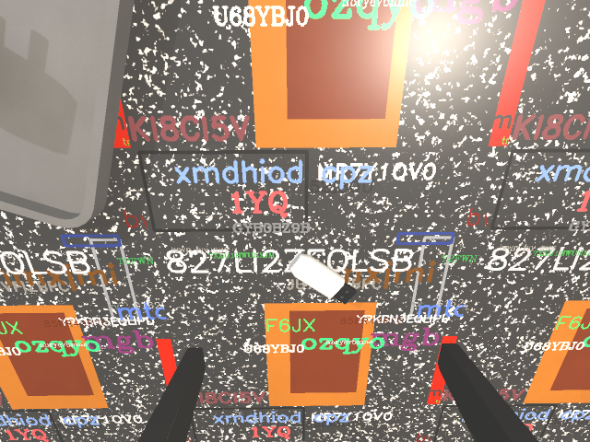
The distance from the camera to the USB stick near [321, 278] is 19.6 cm.
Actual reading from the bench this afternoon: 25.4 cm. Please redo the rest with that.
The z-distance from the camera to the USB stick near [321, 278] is 25.4 cm.
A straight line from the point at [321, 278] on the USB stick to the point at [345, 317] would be 5.7 cm long.
